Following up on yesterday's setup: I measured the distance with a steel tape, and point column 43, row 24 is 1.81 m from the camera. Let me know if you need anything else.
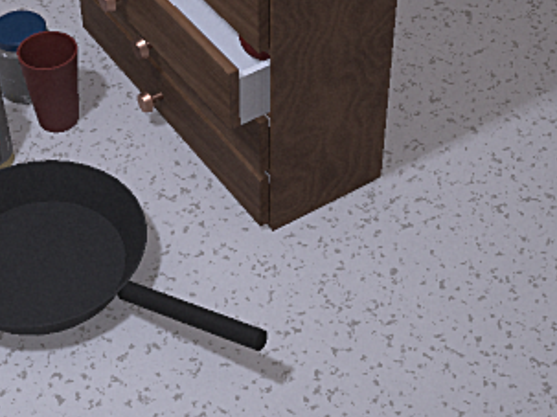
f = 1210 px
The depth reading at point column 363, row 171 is 1.74 m.
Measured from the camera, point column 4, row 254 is 1.66 m away.
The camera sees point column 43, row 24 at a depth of 1.81 m.
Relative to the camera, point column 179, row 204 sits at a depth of 1.73 m.
